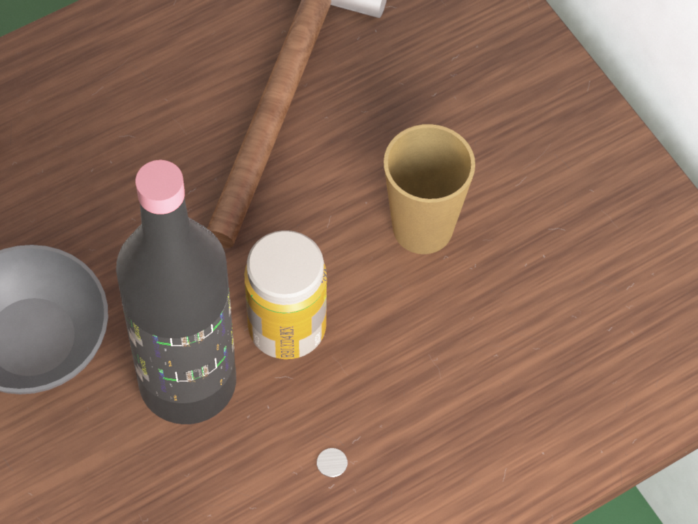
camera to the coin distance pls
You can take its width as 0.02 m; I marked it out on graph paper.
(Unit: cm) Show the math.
Real size ~ 2.0 cm (as stated)
Edges: (317, 462), (347, 462)
Size in pixels = 347 - 317 = 30 px
Focal length ~ 1880 px
Depth = focal length * real size / size in pixels = 1880 * 2.0 / 30 = 125.3 cm
